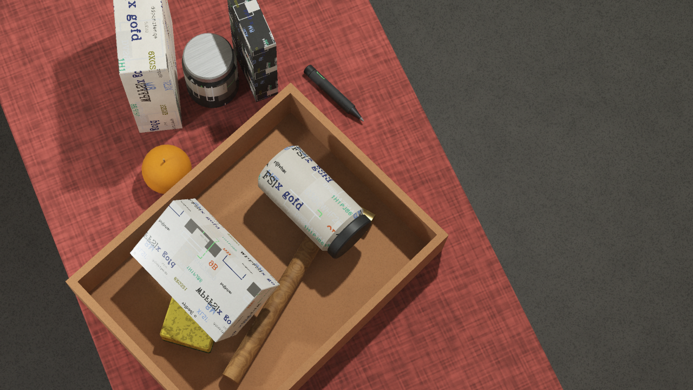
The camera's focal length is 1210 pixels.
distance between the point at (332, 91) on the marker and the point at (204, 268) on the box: 0.34 meters
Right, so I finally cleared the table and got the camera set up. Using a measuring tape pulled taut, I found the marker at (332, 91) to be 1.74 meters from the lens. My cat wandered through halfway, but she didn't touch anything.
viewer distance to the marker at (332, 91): 1.74 meters
